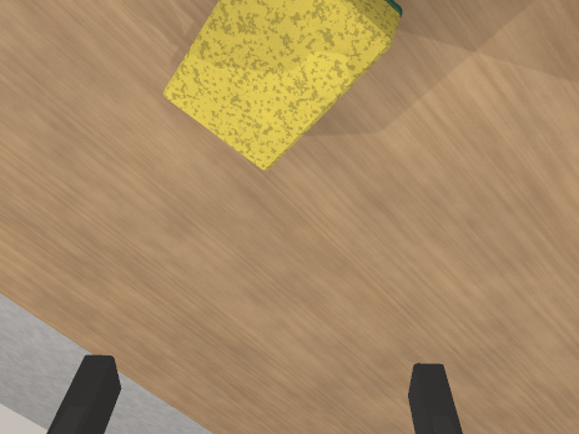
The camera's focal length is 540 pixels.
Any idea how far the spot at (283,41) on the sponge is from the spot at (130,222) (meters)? 0.255 meters
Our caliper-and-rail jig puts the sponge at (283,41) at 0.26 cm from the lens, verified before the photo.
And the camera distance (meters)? About 0.259 meters, going by the photo. Is 0.26 cm a typo?
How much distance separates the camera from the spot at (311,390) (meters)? 0.575 meters
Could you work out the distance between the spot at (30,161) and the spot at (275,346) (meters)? 0.276 meters
